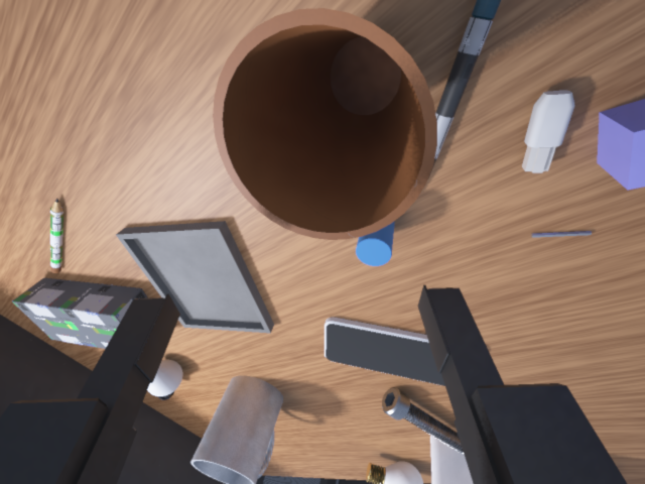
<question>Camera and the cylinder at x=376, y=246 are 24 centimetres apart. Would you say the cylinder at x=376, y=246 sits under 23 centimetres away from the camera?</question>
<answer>nope</answer>
